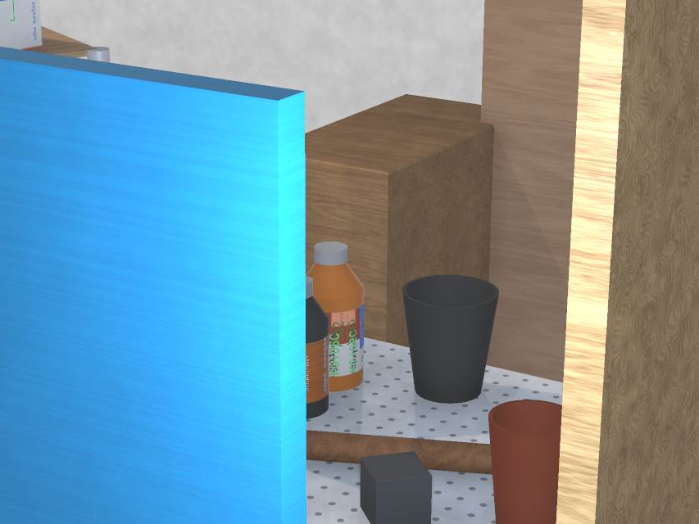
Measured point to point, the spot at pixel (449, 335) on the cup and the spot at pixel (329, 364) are 12 cm apart.
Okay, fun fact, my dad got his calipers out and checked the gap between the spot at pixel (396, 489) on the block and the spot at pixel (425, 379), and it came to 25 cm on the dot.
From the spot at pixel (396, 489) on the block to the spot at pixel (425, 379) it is 25 cm.
